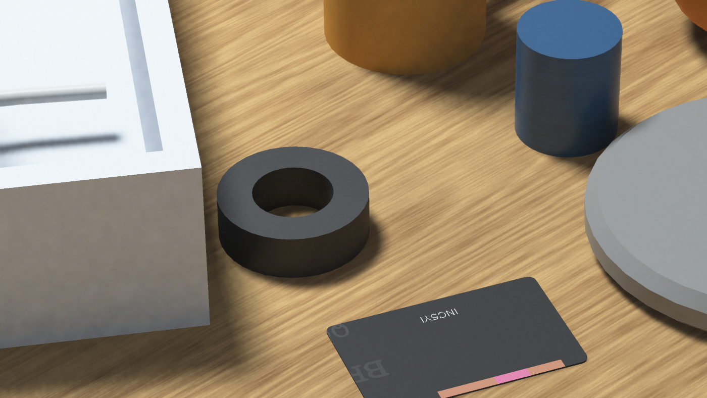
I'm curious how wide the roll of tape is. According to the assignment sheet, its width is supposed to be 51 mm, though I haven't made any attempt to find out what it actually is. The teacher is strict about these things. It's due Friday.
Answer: roughly 59 mm
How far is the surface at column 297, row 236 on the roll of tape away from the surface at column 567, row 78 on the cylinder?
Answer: roughly 132 mm
